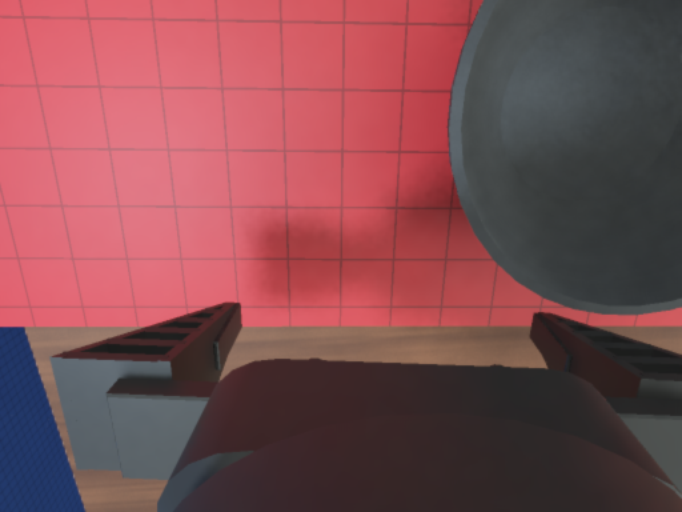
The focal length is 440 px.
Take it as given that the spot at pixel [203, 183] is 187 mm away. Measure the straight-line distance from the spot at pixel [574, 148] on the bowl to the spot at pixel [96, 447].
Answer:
198 mm.
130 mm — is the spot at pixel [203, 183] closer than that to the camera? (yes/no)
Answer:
No.
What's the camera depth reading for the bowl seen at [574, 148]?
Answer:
181 mm.
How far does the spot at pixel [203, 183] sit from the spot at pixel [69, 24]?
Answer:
74 mm.
